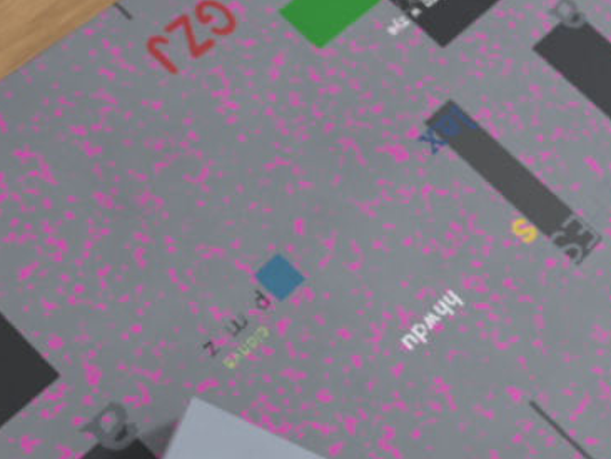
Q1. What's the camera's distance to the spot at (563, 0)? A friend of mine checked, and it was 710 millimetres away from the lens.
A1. 710 millimetres

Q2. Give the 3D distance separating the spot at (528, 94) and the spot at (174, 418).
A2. about 319 millimetres

